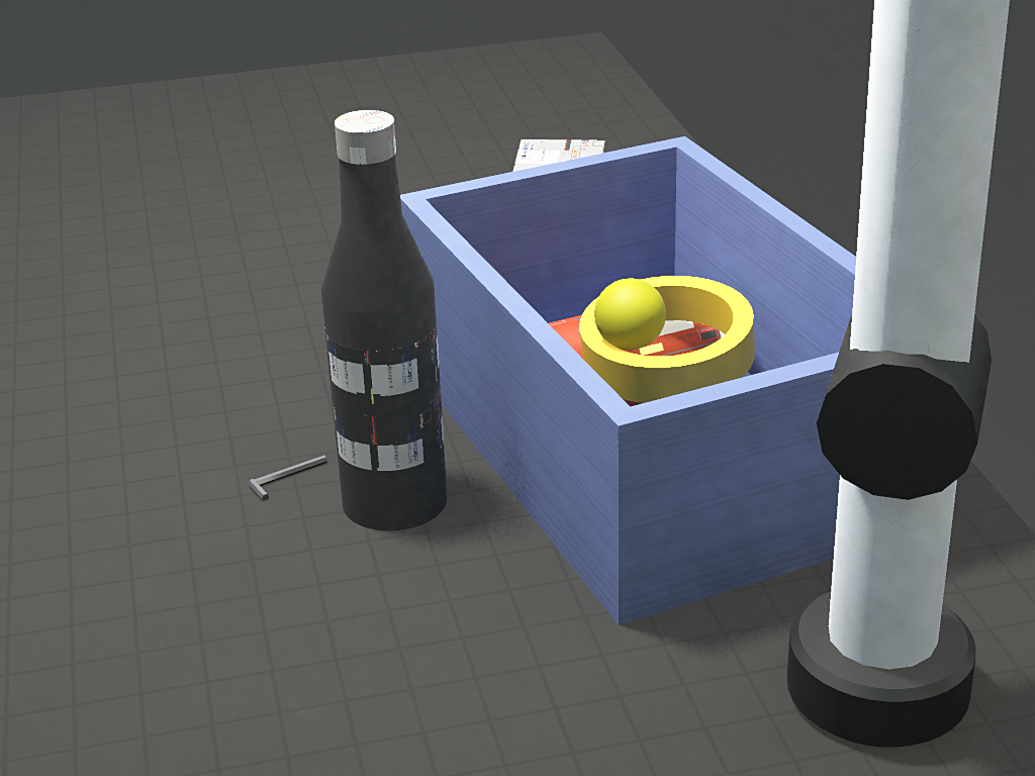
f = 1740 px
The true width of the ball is 3.9 centimeters.
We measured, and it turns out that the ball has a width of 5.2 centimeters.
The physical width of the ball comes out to 5.2 centimeters.
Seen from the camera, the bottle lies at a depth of 121.3 centimeters.
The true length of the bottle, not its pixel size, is 31.5 centimeters.
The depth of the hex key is 135.9 centimeters.
